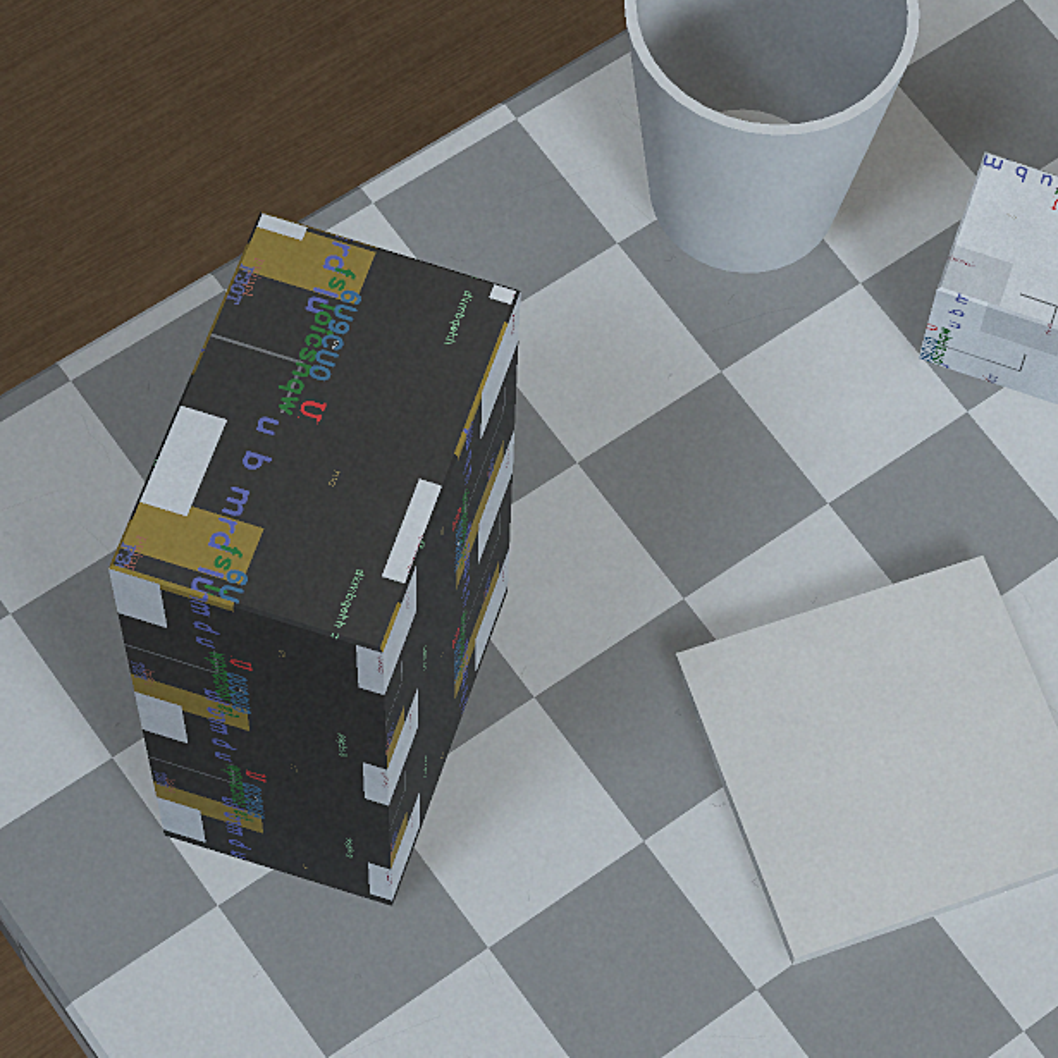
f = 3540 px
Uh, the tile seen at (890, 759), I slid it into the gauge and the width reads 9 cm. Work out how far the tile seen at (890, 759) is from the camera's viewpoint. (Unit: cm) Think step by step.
Physical size ≈ 9.0 cm (your figure)
Opposite edges: (733, 810), (1045, 701)
Apparent size = sqrt((1045 - 733)^2 + (810 - 701)^2) = 330 px
Depth = focal length * physical size / apparent size = 3540 * 9.0 / 330 = 96.5 cm
